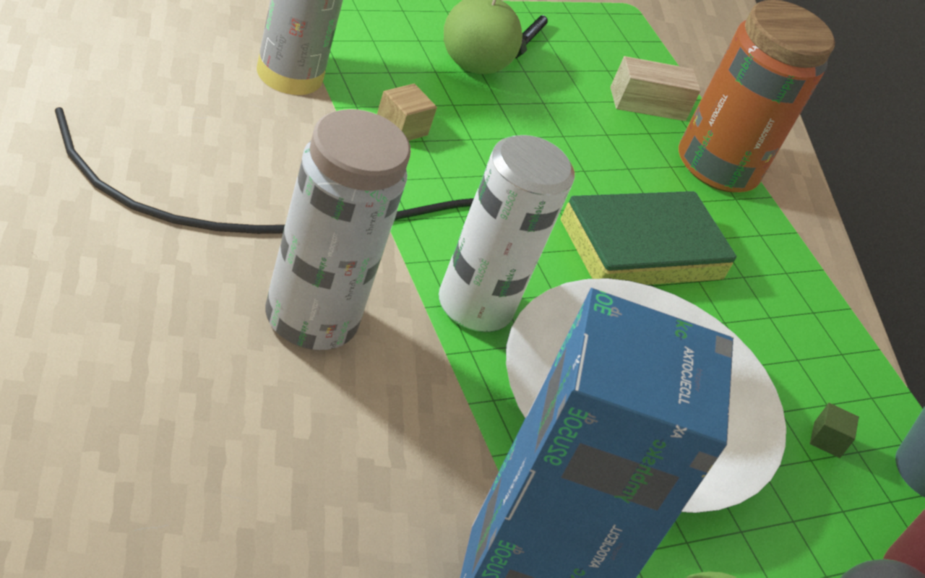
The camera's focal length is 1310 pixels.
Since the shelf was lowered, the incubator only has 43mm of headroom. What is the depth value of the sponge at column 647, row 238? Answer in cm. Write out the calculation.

Physical size ≈ 11.7 cm
Edges: (572, 241), (723, 235)
Size in the image = sqrt((723 - 572)^2 + (241 - 235)^2) = 151 px
Distance from the camera = focal length * physical size / size in the image = 1310 * 11.7 / 151 = 101.5 cm
